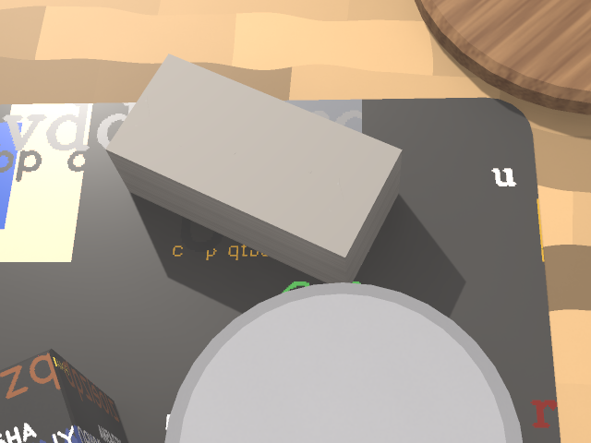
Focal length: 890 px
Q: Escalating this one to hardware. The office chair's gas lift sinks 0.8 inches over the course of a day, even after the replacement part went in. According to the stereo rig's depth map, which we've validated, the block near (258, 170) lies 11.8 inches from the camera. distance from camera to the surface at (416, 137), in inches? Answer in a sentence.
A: Measured from the camera, the surface at (416, 137) is 13.3 inches away.
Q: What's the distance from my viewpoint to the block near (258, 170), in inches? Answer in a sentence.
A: The distance from the camera to the block near (258, 170) is 11.8 inches.
